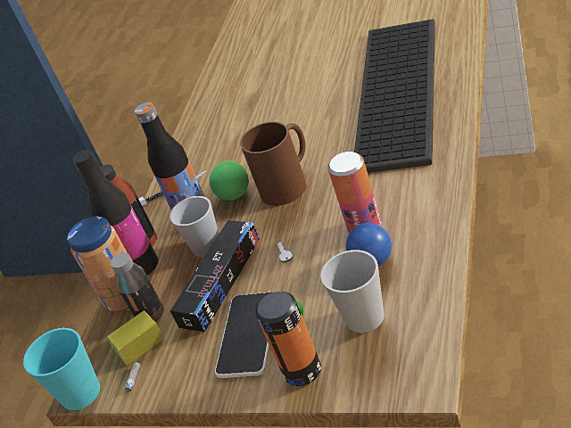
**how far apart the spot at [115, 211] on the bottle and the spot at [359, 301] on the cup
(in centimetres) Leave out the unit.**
41.4

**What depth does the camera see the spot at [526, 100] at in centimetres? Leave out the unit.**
262

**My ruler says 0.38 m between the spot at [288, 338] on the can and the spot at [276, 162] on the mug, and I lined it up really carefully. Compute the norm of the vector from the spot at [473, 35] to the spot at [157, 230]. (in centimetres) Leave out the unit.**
69.1

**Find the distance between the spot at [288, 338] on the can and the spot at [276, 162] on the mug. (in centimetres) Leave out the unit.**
38

